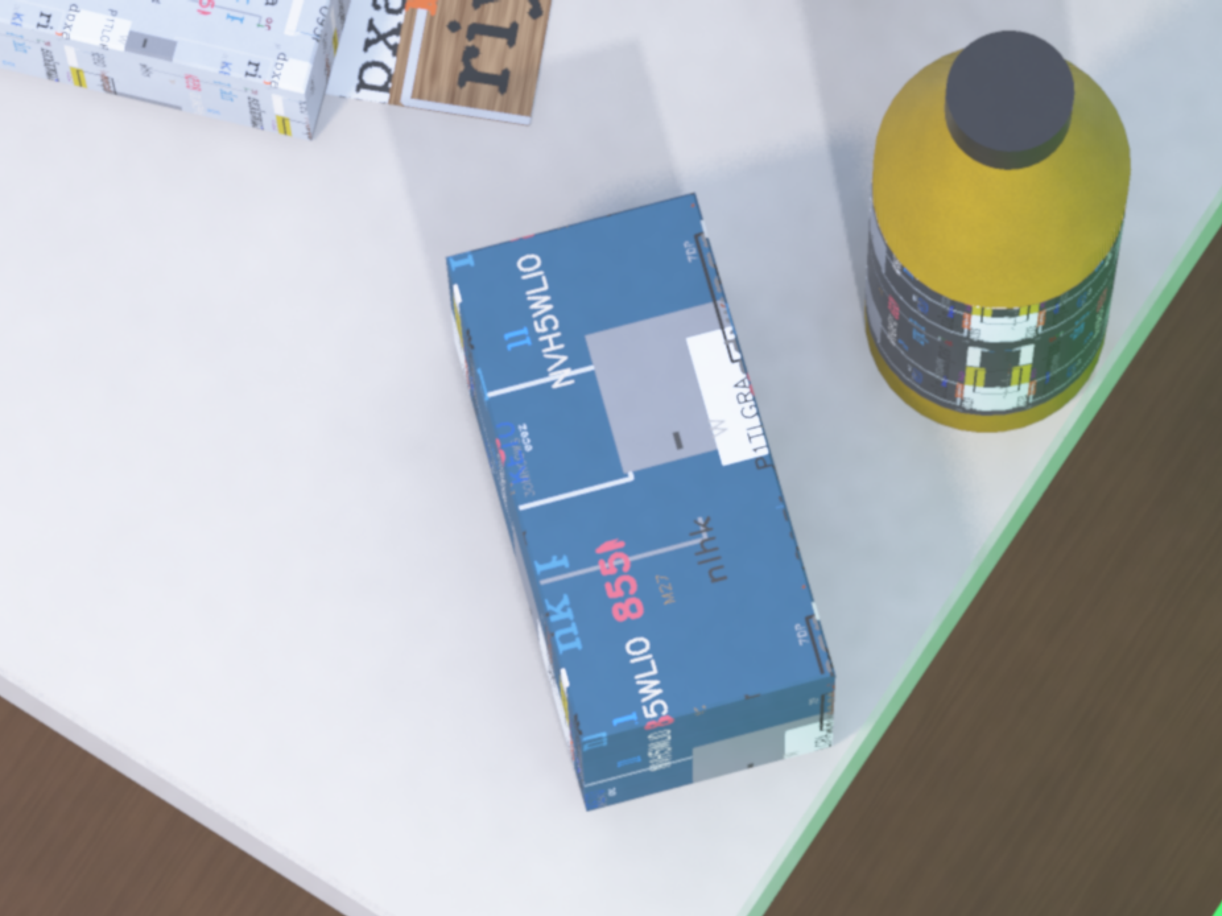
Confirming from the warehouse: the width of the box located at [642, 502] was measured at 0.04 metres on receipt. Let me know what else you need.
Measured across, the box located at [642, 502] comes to 0.04 metres.
